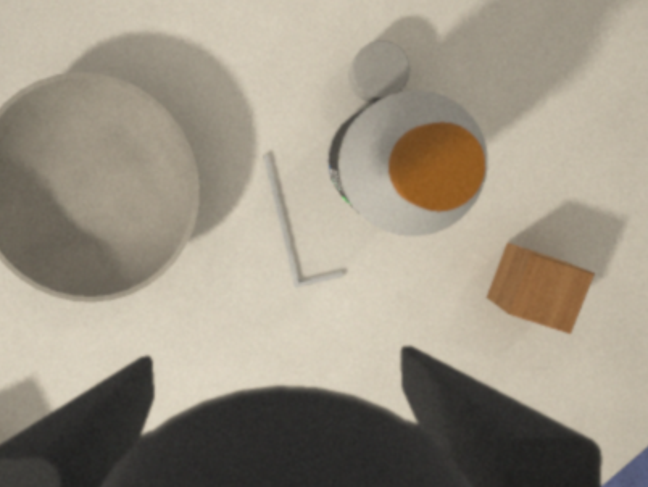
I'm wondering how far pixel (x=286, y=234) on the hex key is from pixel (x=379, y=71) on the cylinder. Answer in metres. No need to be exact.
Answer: Roughly 0.1 metres in a straight line.
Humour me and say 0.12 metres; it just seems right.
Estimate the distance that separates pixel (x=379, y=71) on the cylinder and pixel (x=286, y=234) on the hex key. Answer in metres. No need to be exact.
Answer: Looks like 0.1 metres.
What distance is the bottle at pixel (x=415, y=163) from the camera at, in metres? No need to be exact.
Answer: Its depth is about 0.18 metres.
